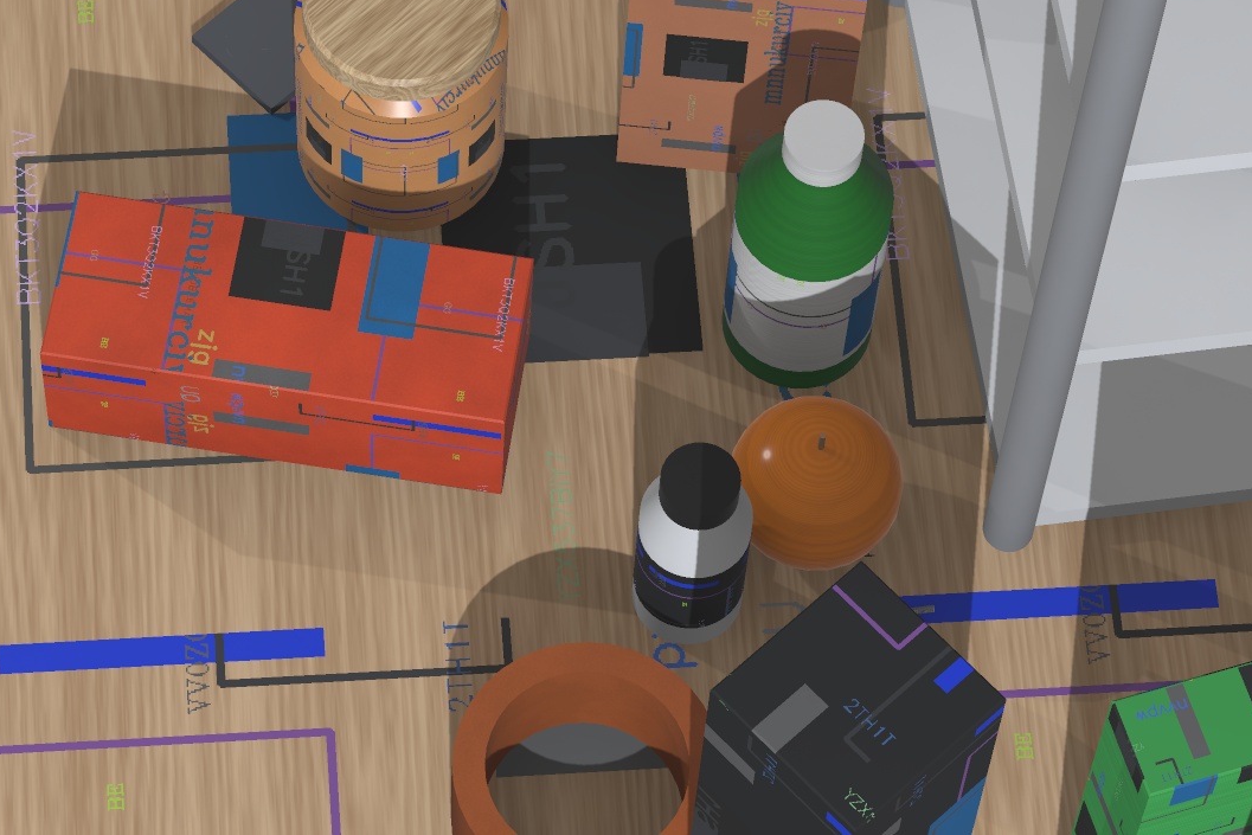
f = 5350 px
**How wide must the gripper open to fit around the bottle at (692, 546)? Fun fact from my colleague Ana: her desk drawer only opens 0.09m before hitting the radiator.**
0.04m

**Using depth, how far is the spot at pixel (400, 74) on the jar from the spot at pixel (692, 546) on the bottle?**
0.21m

